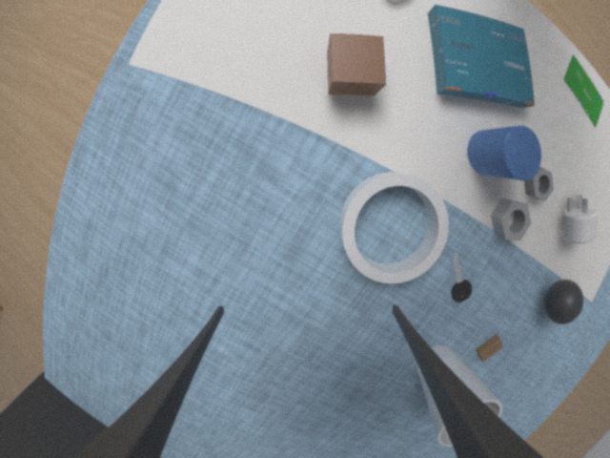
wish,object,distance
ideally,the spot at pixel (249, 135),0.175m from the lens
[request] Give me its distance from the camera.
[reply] ~0.24m
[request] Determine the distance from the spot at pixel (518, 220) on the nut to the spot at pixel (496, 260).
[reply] ~0.049m
